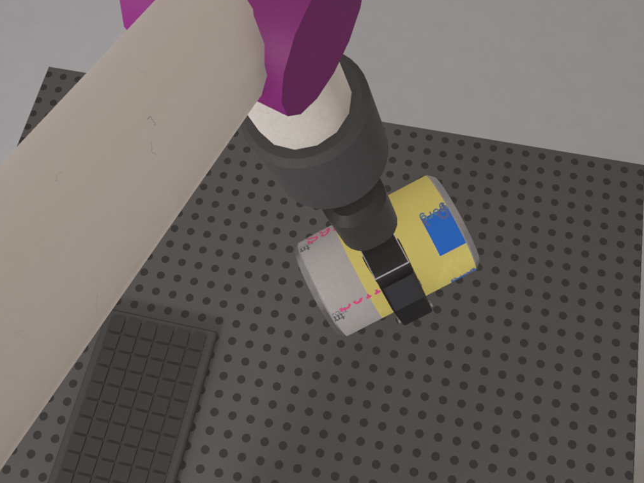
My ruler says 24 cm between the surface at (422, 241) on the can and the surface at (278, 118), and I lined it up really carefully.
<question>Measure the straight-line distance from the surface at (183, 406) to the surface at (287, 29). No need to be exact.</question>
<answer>70 cm</answer>
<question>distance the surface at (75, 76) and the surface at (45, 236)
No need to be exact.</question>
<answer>96 cm</answer>
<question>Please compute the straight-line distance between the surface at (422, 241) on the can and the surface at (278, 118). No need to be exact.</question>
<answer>24 cm</answer>
